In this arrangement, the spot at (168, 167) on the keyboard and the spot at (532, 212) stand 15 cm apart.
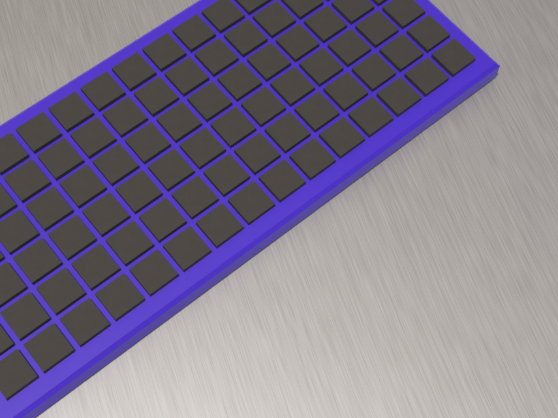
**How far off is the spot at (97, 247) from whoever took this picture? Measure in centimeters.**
about 39 cm

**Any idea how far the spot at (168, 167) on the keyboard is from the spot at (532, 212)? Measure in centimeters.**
15 cm

